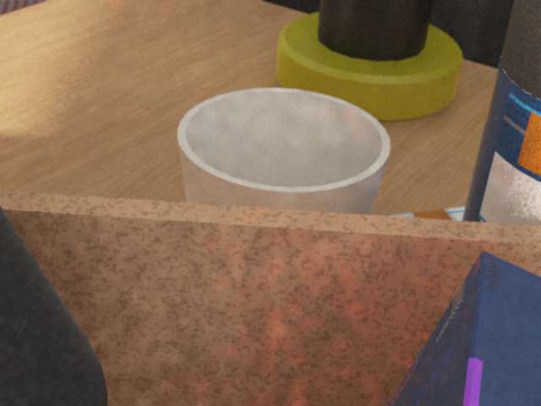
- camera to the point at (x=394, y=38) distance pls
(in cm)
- 53 cm.
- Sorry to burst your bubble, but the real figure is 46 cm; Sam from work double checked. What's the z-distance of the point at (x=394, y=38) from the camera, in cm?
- 46 cm.
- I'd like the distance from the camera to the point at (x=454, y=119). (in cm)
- 47.5 cm.
